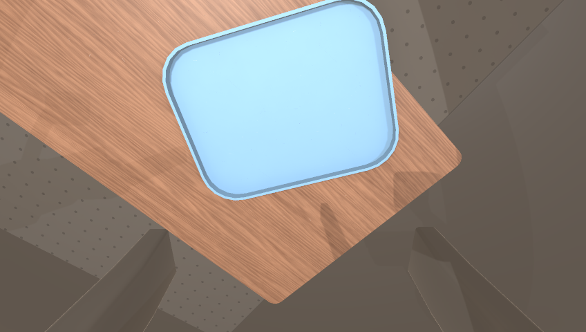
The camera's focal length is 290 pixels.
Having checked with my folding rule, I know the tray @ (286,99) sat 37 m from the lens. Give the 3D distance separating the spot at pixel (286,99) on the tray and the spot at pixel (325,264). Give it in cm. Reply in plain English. My estimate is 27.8 centimeters.
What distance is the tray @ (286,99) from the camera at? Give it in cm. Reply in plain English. It looks closer to 36.7 centimeters, so I'd double-check that 37 m.
